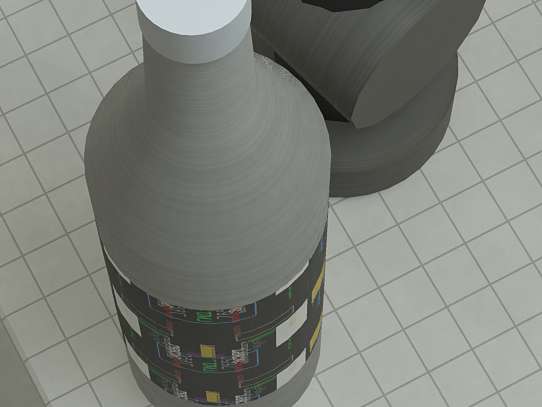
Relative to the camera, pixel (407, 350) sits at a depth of 811 millimeters.
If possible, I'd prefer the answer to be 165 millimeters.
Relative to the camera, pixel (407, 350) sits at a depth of 811 millimeters.
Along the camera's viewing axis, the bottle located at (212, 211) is 608 millimeters out.
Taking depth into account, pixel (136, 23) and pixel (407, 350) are 179 millimeters apart.
